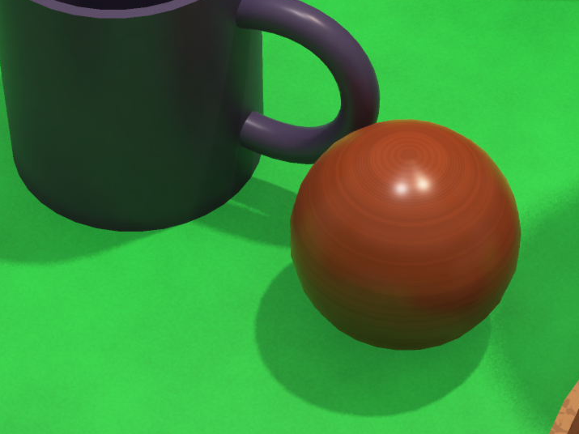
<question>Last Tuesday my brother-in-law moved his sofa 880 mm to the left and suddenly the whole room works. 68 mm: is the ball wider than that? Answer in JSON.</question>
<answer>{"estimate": false}</answer>
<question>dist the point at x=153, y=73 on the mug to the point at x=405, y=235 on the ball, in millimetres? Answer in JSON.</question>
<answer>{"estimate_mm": 77}</answer>
